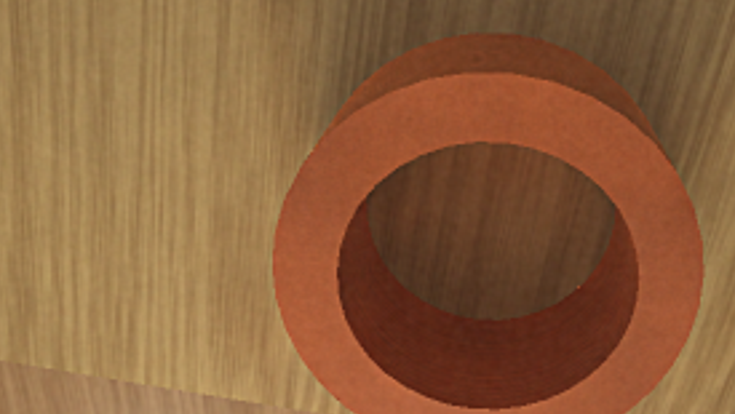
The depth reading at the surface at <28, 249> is 27 centimeters.
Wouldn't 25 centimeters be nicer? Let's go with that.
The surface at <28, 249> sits 27 centimeters from the camera.
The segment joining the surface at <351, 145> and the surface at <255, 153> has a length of 6 centimeters.
